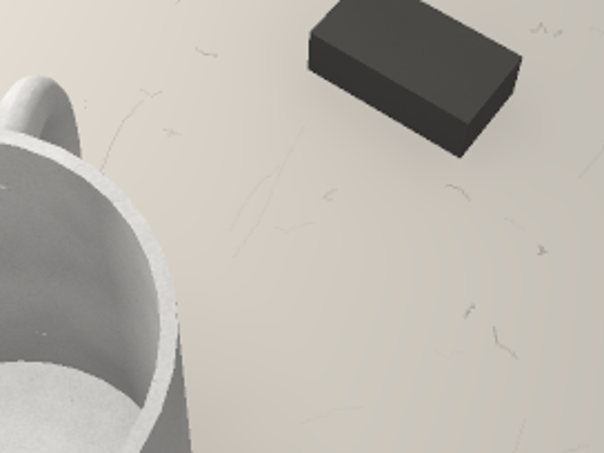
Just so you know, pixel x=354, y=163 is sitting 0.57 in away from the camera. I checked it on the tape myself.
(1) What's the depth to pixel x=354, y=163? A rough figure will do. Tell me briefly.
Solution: That 0.57 in doesn't fit this picture. I'd estimate 15 in.
